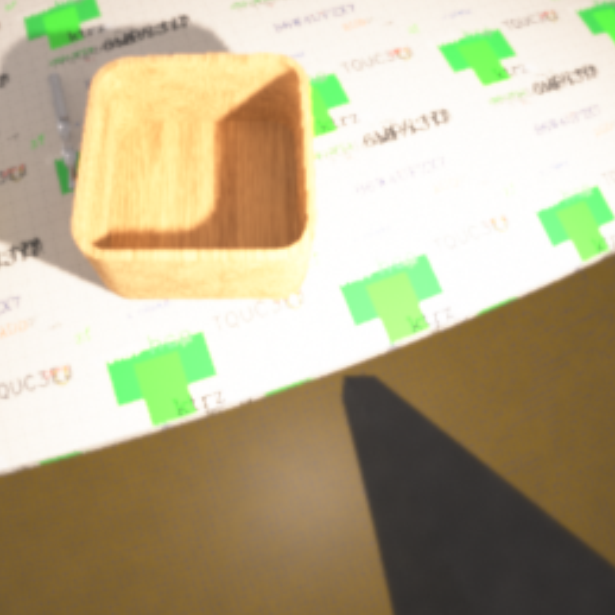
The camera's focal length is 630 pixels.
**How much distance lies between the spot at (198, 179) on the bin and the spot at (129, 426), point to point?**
175 mm

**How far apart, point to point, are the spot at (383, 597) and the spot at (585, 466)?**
469 mm

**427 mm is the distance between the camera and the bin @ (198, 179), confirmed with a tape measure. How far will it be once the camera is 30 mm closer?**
397 mm

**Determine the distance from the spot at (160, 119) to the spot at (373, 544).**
917 mm

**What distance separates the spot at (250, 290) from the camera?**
388 mm

